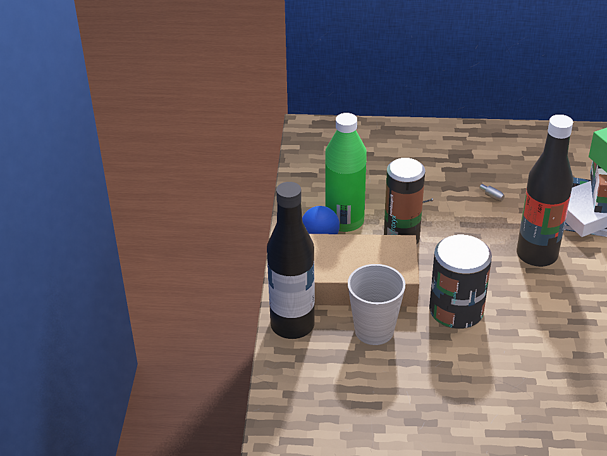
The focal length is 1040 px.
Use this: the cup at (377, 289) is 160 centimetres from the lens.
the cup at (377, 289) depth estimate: 160 centimetres.
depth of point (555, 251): 170 centimetres.
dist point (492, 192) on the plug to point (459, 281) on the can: 35 centimetres.
